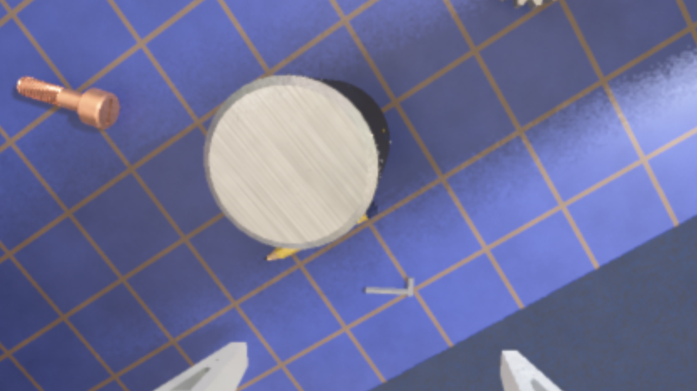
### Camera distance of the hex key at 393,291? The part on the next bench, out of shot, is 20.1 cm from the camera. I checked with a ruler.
31.6 cm

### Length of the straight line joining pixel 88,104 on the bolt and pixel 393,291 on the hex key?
22 cm

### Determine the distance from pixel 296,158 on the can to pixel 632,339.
127.1 cm

